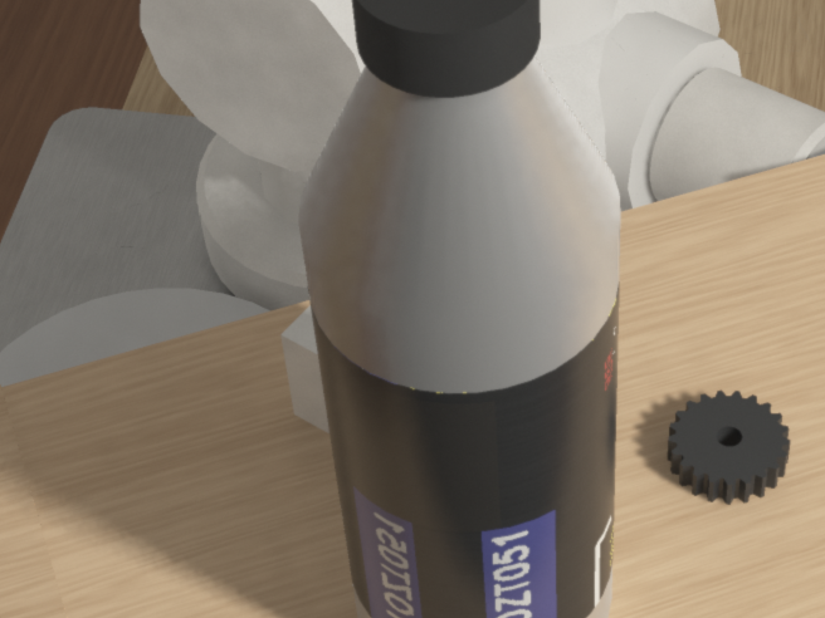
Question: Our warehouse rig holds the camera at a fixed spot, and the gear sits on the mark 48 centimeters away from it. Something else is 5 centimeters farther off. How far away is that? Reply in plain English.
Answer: Going by the figure you gave, it's 53 centimeters.

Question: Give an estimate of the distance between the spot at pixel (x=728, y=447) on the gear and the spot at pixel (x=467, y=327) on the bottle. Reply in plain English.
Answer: The vector from the spot at pixel (x=728, y=447) on the gear to the spot at pixel (x=467, y=327) on the bottle has a length of 14 centimeters.

